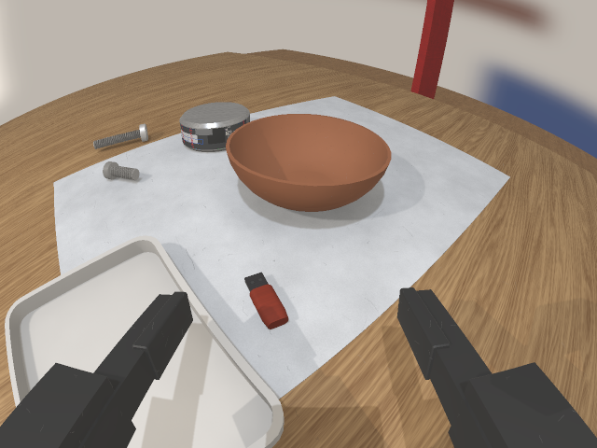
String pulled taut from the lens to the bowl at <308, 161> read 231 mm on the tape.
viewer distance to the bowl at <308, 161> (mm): 231
